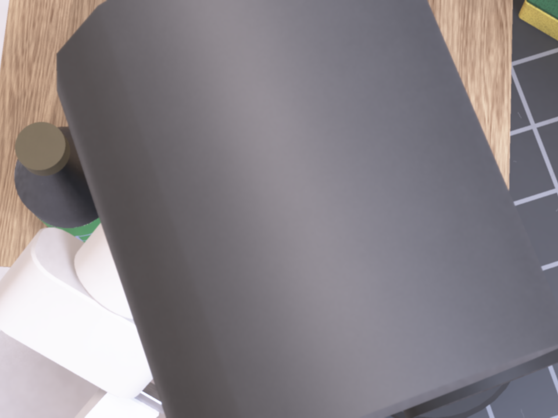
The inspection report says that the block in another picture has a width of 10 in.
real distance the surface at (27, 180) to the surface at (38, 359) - 38.3 in.
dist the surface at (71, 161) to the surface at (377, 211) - 18 in.
